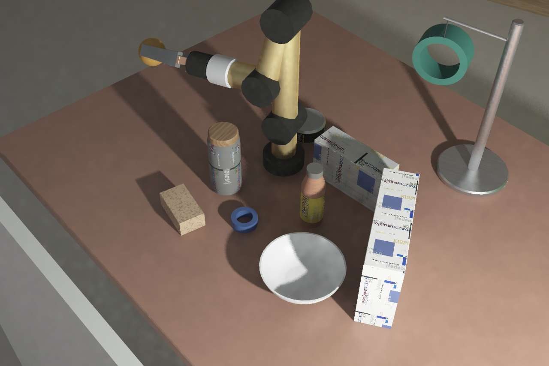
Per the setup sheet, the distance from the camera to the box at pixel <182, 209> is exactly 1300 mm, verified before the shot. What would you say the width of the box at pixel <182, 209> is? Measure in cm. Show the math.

Depth = 130.0 cm, as given
Opposite edges: (169, 217), (195, 200)
Size in pixels = √((195 − 169)² + (217 − 200)²) = 31 px
Focal length ≈ 670 px
Physical size = depth × size in pixels ÷ focal length = 130.0 × 31 ÷ 670 = 6.0 cm
